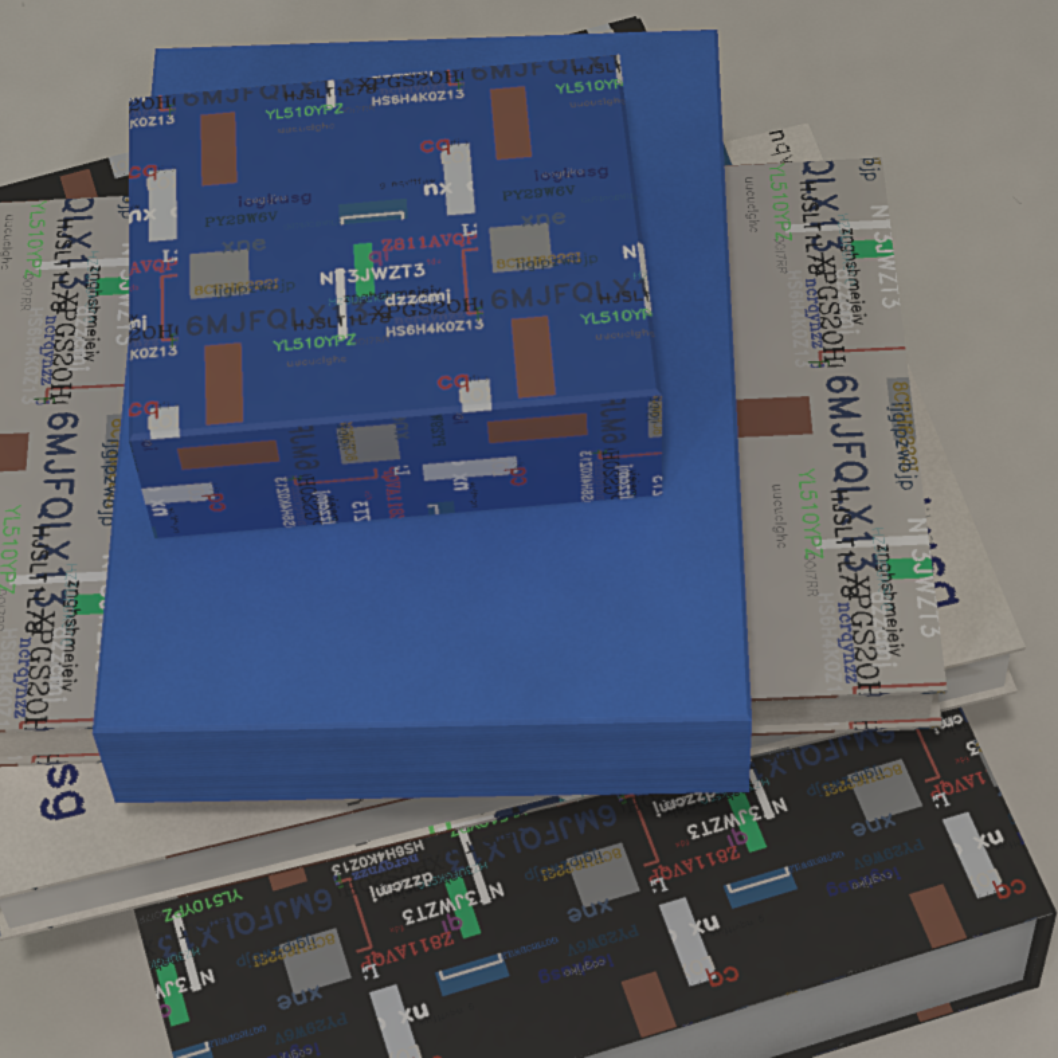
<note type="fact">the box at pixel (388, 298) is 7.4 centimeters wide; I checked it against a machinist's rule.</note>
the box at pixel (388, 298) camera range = 42.3 centimeters.
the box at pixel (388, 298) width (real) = 7.4 centimeters.
